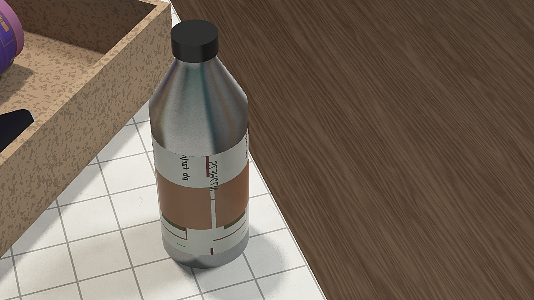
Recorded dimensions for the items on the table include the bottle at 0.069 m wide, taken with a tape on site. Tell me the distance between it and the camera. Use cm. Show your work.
Real size = 6.9 cm (your figure)
Opposite edges: (152, 145), (248, 142)
Size in the image = √((248 - 152)² + (145 - 142)²) = 96 px
Focal length ≈ 870 px
Depth = focal length · real size / size in the image = 870 · 6.9 / 96 = 62.5 cm
